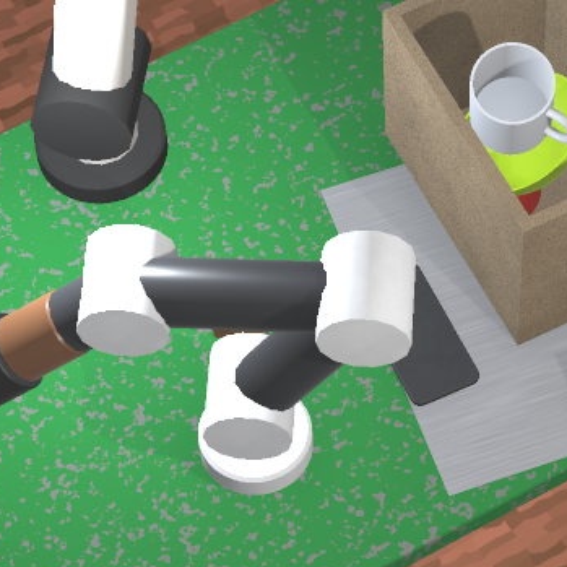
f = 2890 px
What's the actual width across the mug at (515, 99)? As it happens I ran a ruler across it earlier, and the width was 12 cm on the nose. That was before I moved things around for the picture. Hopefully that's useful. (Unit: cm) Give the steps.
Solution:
Physical span ≈ 12.0 cm (from the question)
There's nothing to calculate: the width is 12.0 cm.
